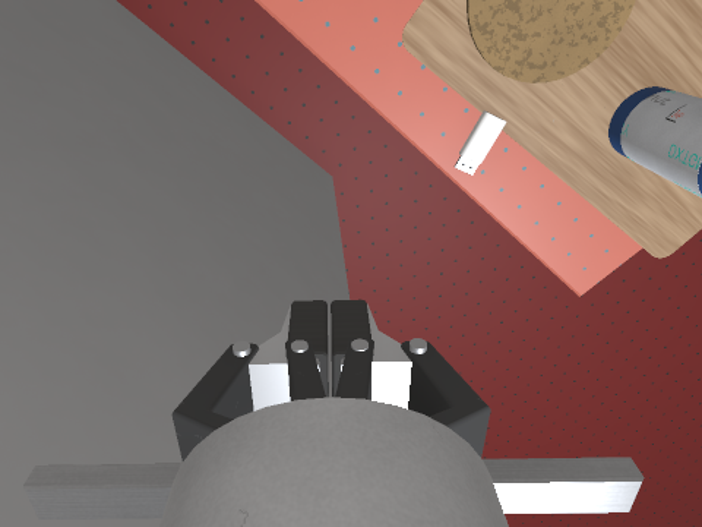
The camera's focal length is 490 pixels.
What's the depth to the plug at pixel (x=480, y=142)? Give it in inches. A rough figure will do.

13 inches

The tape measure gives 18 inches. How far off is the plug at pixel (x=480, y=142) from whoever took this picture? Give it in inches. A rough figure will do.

18 inches

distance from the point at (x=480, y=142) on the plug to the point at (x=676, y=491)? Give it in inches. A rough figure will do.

124 inches

